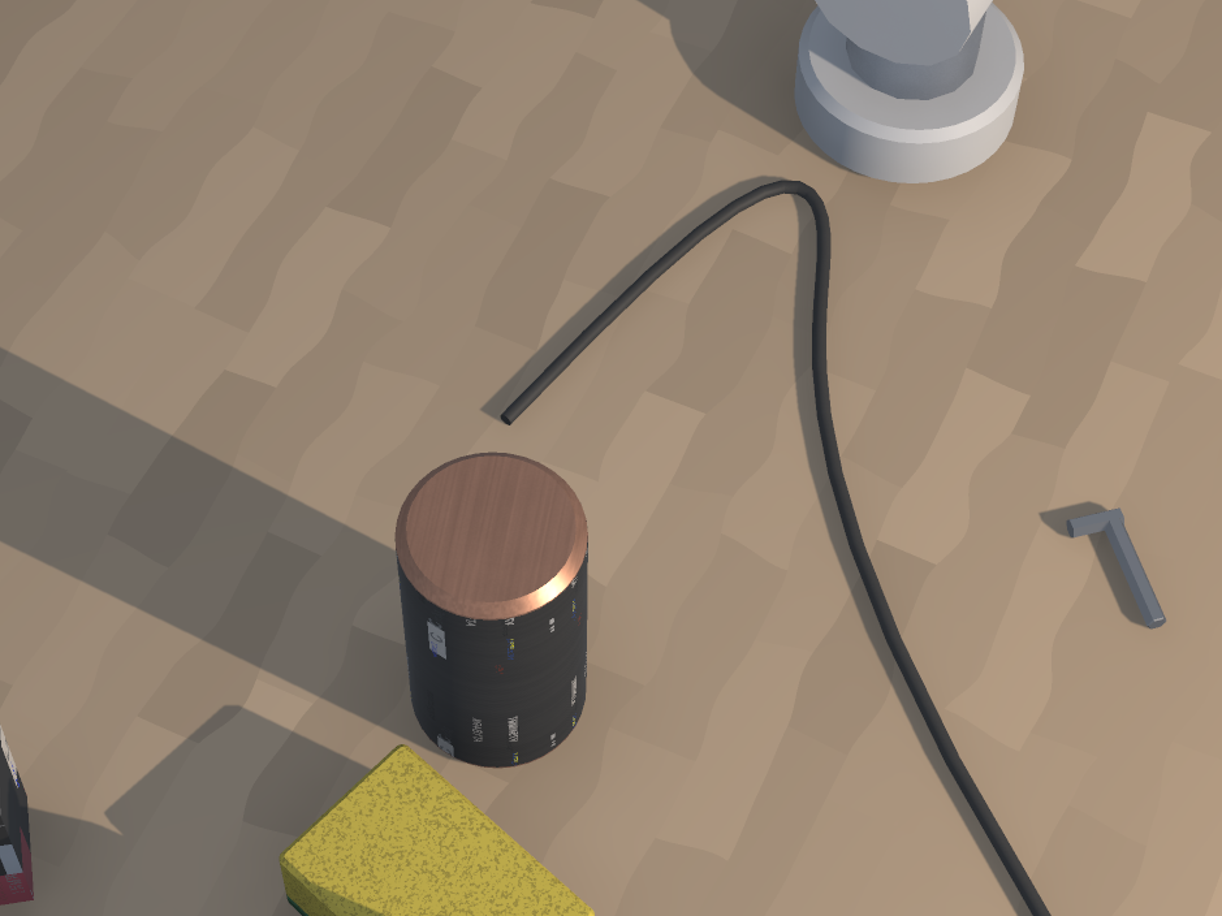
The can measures 6.4 cm across.
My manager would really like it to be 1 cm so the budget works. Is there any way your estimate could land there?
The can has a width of 6.4 cm.
